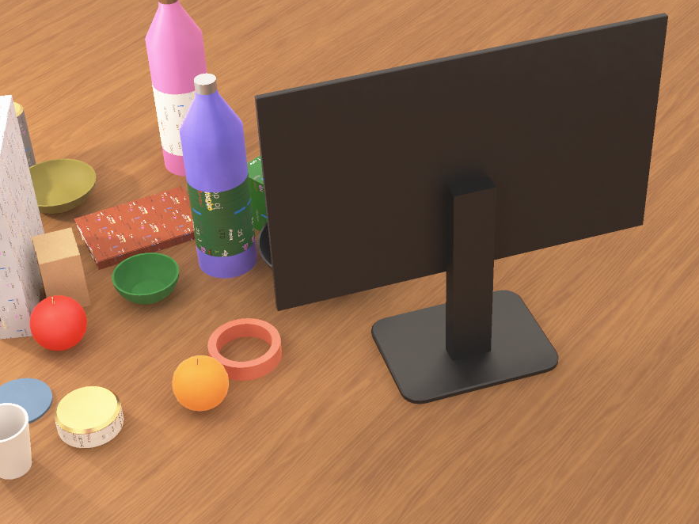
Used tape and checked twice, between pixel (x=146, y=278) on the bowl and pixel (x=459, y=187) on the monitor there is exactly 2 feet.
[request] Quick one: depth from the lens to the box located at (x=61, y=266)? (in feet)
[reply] That's 6.6 feet.
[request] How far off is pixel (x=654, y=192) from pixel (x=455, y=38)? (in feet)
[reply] 2.1 feet
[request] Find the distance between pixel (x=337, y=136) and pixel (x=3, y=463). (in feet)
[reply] Straight line: 2.1 feet.
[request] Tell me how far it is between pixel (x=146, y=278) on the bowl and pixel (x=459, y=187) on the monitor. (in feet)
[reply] I get 2 feet.
